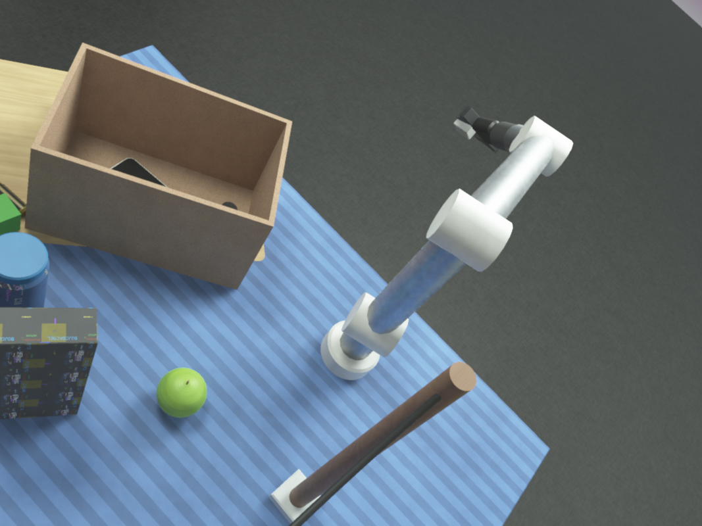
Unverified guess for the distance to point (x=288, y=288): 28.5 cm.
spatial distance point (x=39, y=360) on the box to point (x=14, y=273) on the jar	11.8 cm.
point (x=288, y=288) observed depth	105.5 cm.
